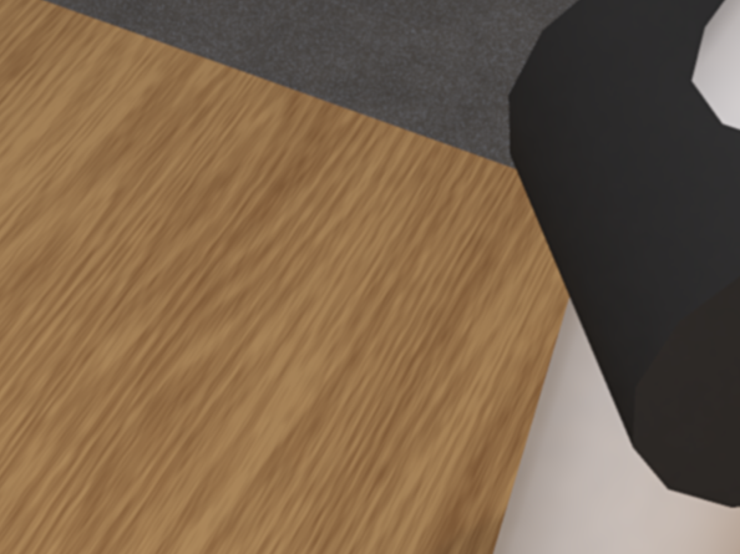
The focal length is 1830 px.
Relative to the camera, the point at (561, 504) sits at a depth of 37 cm.
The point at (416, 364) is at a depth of 56.9 cm.
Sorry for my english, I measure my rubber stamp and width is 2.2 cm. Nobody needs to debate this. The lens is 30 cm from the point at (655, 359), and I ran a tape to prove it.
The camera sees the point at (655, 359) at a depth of 30 cm.
